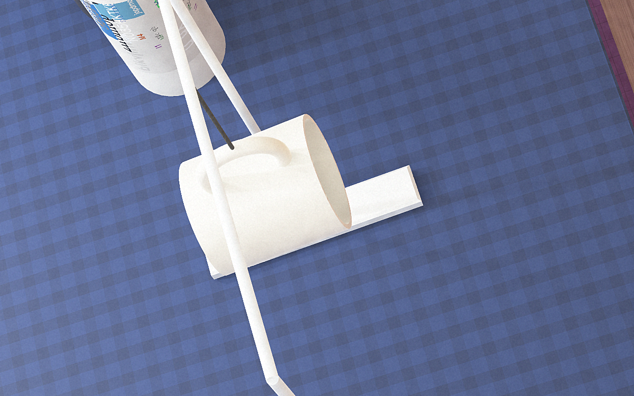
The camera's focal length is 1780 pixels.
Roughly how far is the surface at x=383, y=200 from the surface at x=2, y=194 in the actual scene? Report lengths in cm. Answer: 29.8
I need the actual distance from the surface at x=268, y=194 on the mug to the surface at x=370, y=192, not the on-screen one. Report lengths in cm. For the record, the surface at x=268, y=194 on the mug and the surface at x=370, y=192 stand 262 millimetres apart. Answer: 26.2
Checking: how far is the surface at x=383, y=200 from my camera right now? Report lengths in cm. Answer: 127.2
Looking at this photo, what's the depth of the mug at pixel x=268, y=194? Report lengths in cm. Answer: 102.3
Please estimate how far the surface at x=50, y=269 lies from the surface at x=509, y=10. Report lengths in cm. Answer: 39
